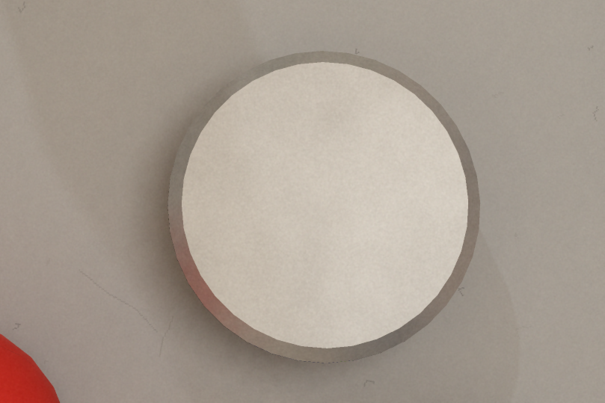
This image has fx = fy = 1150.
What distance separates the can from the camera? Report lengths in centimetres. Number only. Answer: 30.8
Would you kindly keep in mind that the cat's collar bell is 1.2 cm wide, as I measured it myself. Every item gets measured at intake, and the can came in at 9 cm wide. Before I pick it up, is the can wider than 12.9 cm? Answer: no
